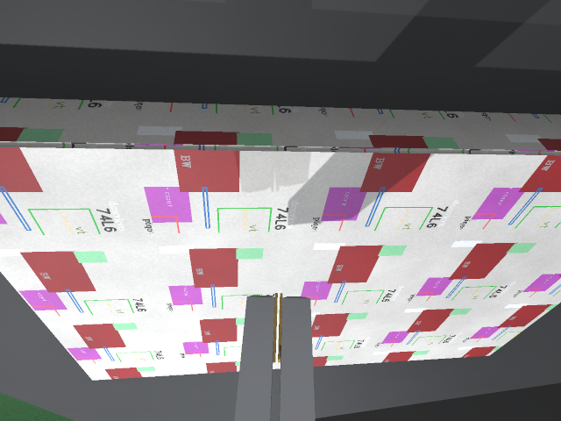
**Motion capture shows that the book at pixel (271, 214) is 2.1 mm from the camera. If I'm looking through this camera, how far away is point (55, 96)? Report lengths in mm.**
Around 102 mm

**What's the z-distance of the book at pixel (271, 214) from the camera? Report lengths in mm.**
Roughly 117 mm. The 2.1 mm figure must have the wrong number or unit.

